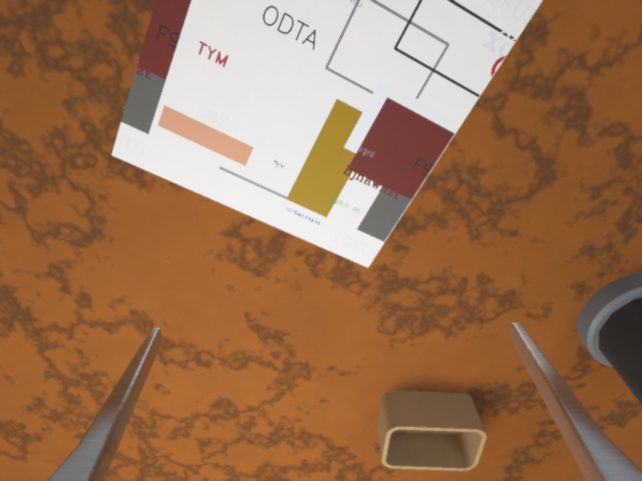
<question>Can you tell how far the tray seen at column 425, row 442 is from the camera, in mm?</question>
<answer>443 millimeters</answer>
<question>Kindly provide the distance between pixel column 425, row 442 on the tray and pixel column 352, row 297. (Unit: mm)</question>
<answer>185 millimeters</answer>
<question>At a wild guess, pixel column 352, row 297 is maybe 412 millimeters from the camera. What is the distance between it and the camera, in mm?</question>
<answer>376 millimeters</answer>
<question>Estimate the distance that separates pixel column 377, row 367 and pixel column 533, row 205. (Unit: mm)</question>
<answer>196 millimeters</answer>
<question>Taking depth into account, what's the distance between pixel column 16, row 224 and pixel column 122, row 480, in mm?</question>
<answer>320 millimeters</answer>
